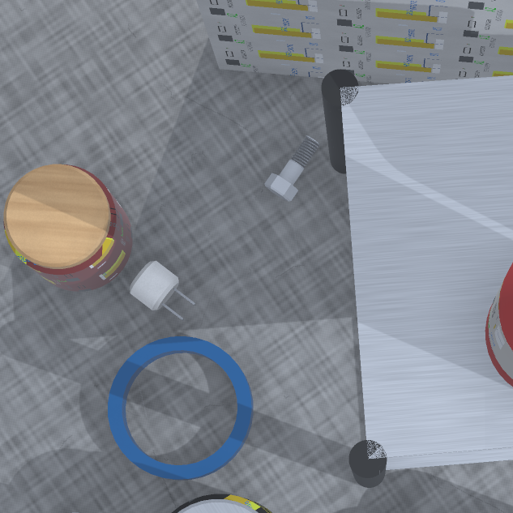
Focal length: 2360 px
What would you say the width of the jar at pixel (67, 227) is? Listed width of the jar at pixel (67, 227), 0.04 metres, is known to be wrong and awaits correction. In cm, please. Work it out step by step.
Distance from the camera ~ 147.5 cm
Endpoints: (33, 269), (103, 185)
Size in the image = sqrt((103 - 33)**2 + (269 - 185)**2) = 109 px
Physical size = distance from the camera * size in the image / focal length = 147.5 * 109 / 2360 = 6.8 cm
